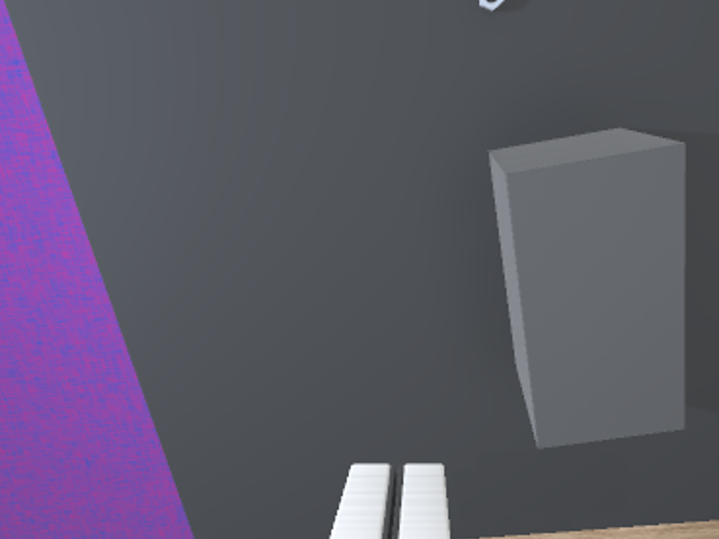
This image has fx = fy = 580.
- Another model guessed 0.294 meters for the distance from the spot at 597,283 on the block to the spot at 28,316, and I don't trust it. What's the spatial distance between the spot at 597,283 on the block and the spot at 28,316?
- 1.223 meters
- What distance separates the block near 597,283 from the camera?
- 0.191 meters
